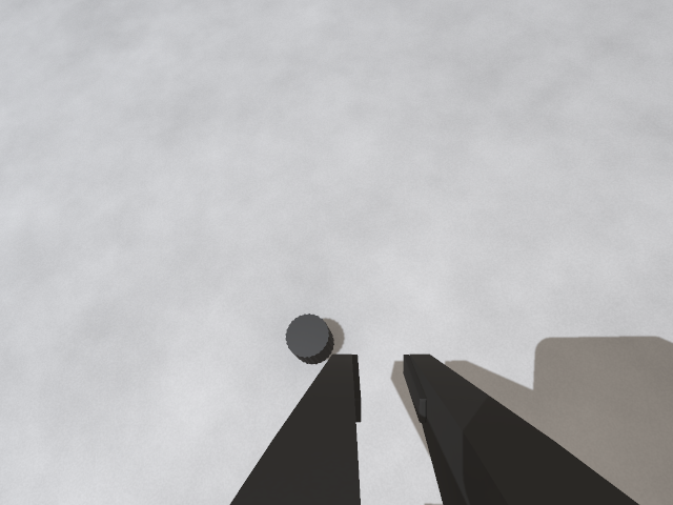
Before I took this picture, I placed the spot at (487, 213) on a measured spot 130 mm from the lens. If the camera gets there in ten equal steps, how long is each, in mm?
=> 13 mm
